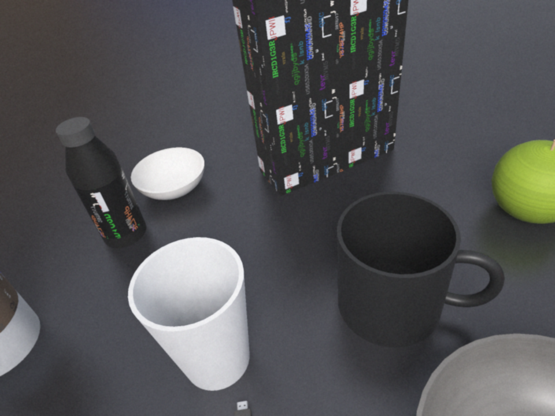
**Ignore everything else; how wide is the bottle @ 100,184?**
Looks like 0.047 m.

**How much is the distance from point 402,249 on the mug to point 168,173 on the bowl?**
0.308 m or so.

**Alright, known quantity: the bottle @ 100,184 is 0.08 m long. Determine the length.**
0.08 m, going by the figure you gave.

